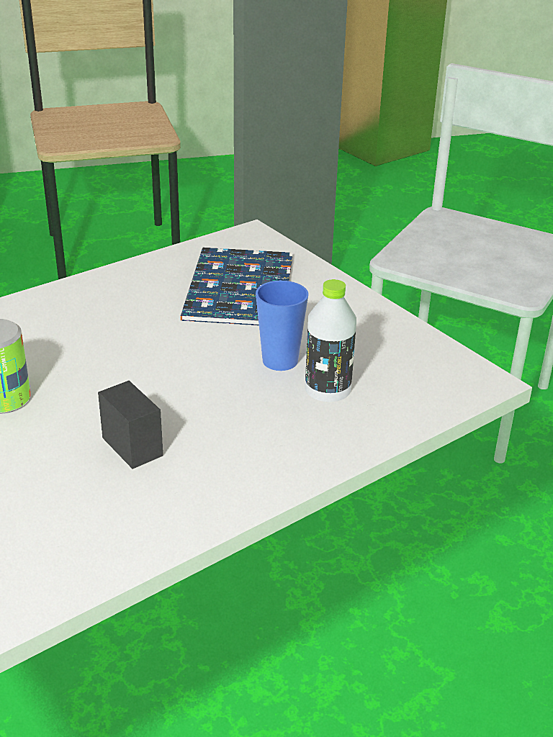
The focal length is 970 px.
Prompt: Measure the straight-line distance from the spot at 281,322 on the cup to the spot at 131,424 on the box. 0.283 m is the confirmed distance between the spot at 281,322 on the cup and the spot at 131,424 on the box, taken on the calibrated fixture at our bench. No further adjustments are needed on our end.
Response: 0.283 m.

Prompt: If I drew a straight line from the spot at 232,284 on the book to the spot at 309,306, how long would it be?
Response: 0.136 m.

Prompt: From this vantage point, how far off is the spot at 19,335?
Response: 1.271 m.

